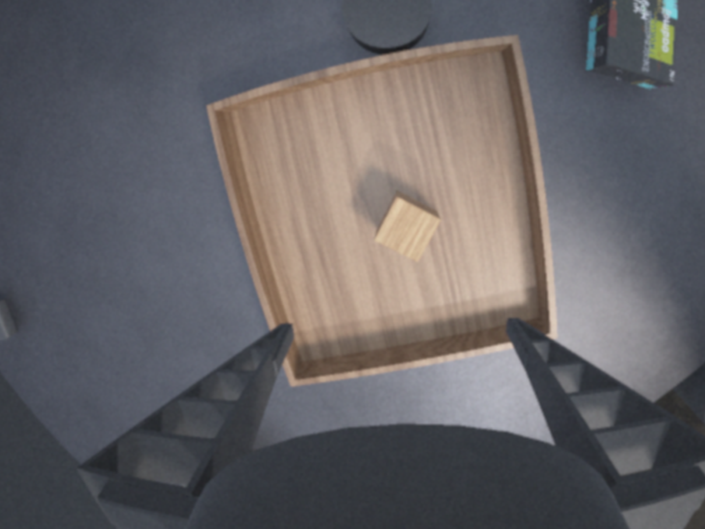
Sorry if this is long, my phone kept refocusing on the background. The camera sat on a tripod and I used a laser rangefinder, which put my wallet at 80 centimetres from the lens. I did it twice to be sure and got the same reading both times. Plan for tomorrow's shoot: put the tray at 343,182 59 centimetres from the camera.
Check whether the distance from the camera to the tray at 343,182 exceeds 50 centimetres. no
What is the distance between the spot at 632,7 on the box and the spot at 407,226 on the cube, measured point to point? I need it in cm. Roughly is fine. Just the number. 21
